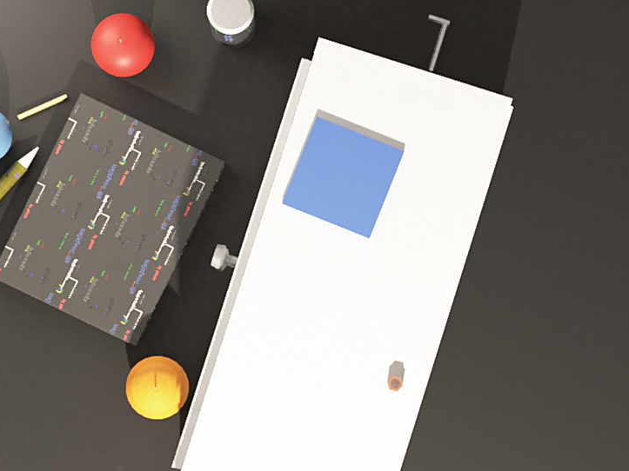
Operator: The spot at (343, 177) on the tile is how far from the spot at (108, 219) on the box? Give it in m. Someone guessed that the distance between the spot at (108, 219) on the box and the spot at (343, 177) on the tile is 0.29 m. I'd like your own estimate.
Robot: 0.33 m.
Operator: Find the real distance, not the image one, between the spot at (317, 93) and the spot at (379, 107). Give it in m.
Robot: 0.07 m.
